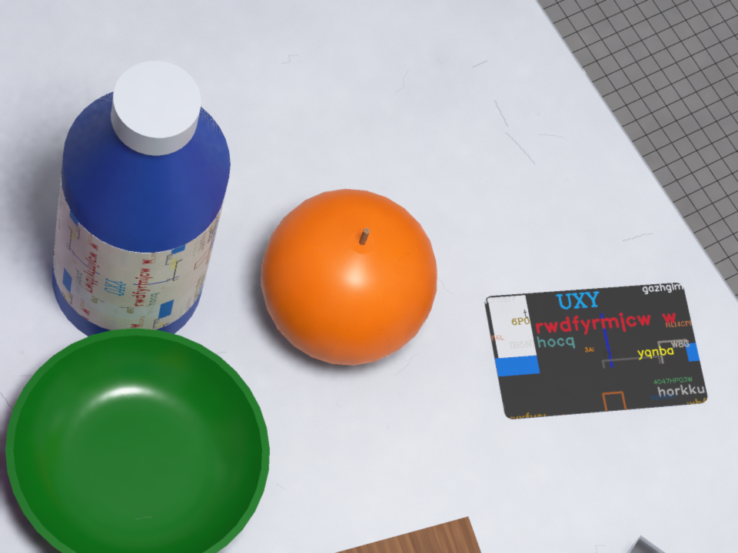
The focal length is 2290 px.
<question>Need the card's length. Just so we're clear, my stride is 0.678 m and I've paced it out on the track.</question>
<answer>0.086 m</answer>
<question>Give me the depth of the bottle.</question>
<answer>0.803 m</answer>
